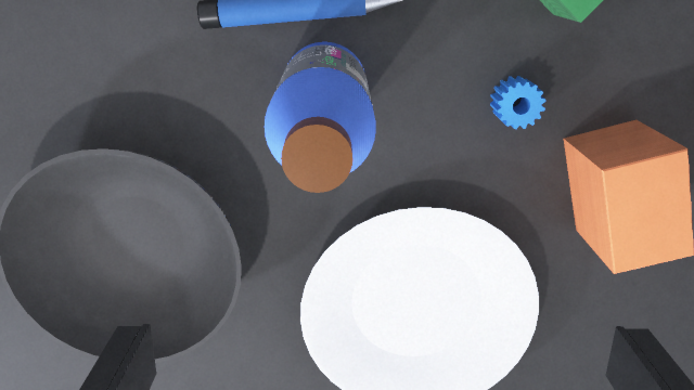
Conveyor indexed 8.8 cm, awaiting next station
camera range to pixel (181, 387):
48.5 cm
